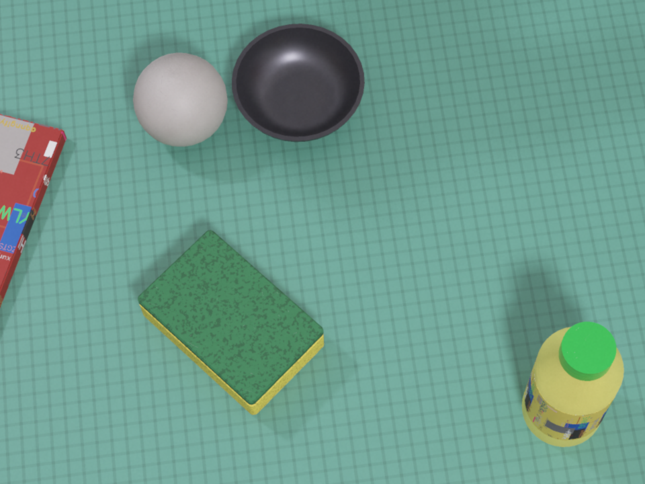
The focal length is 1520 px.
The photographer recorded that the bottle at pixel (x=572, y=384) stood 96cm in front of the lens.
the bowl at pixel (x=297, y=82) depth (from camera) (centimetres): 116.6
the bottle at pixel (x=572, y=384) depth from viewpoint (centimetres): 96
